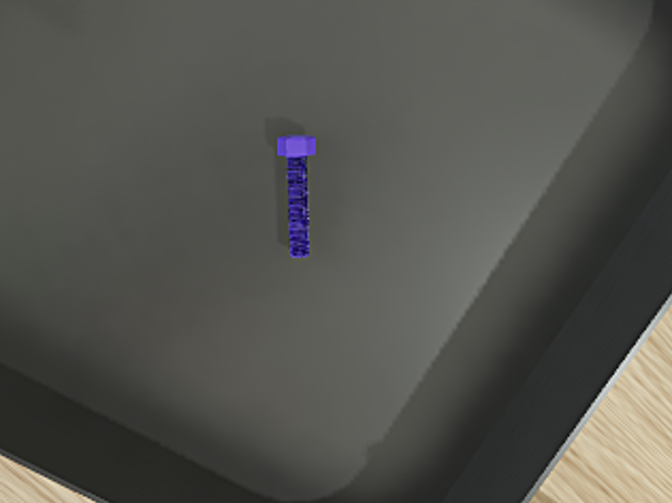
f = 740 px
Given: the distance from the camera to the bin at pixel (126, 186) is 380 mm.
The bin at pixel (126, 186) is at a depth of 380 mm.
